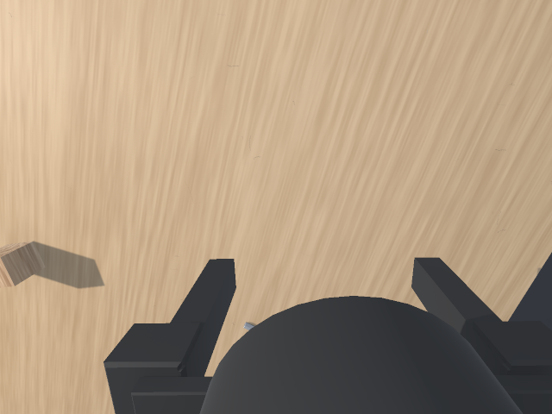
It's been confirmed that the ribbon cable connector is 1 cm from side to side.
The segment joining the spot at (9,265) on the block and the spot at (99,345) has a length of 12.3 cm.
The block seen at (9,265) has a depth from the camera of 28.7 cm.
